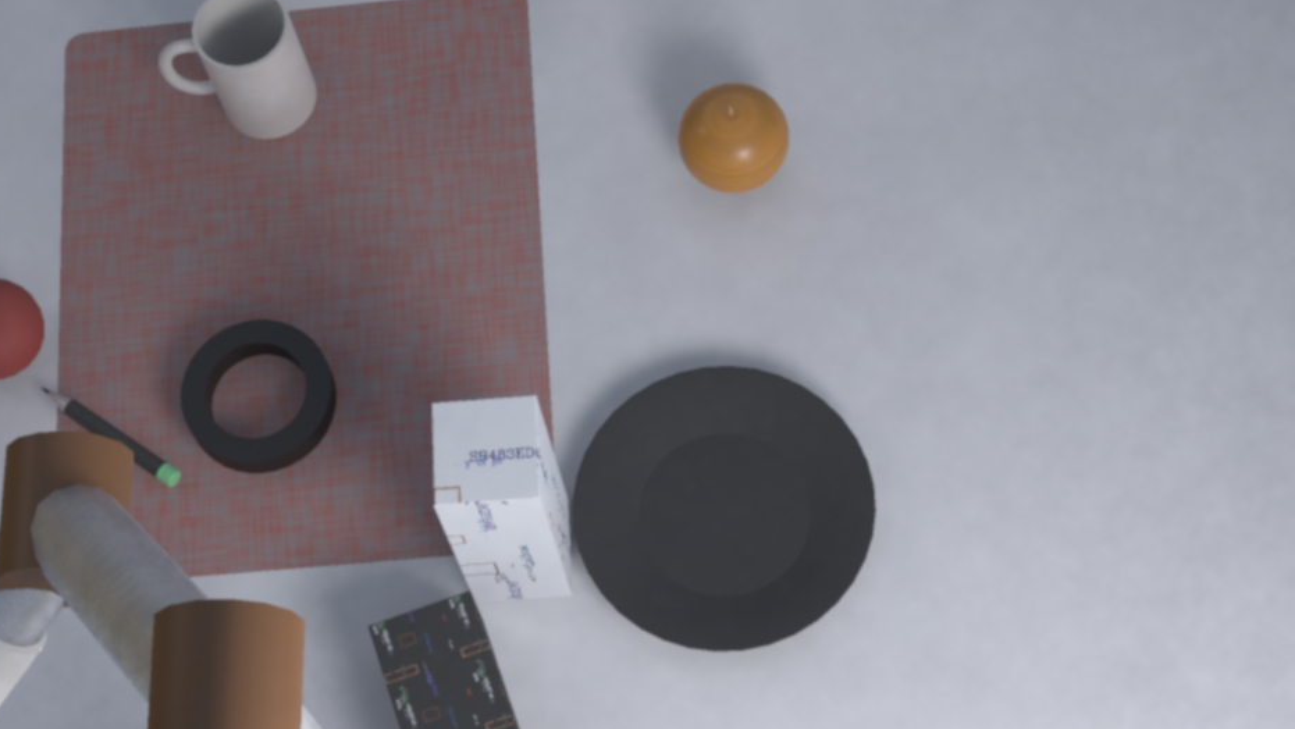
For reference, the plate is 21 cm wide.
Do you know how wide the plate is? Using the given value, 21 cm.
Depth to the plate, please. 199 cm.
